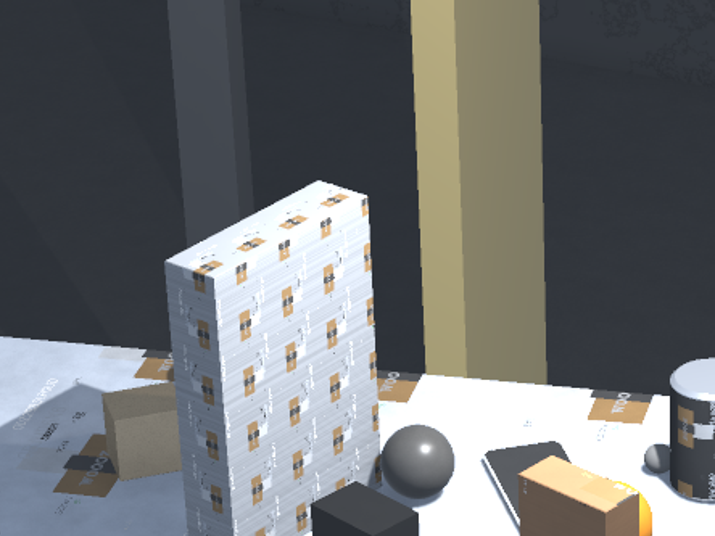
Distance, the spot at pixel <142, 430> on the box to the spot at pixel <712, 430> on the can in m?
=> 0.51
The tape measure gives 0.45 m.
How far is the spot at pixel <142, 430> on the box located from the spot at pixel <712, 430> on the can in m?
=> 0.45
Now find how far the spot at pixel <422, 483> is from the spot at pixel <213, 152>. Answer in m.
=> 1.02
